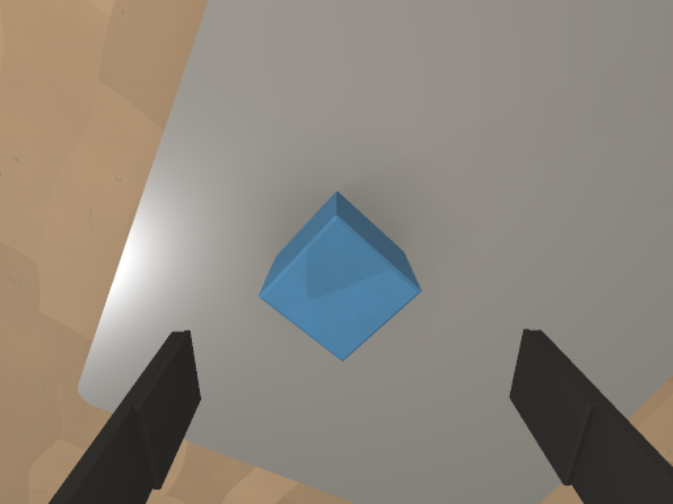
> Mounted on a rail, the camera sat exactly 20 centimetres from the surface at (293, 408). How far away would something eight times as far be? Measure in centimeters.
160
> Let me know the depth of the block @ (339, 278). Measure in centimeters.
12.8
